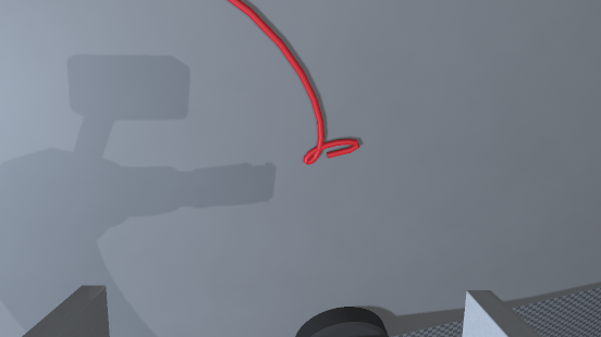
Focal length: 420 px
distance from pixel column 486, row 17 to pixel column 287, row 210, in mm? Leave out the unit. 186
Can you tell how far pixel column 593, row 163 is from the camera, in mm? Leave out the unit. 344
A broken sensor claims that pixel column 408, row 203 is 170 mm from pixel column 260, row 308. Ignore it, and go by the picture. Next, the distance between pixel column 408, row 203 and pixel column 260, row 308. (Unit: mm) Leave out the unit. 158
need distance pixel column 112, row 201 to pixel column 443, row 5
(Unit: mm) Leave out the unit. 254
